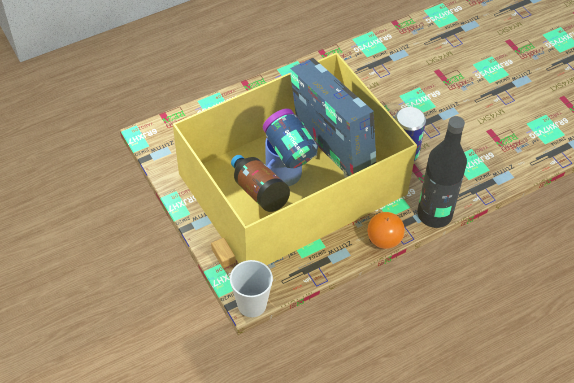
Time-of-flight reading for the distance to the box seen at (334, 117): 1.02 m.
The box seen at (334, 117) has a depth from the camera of 1.02 m.
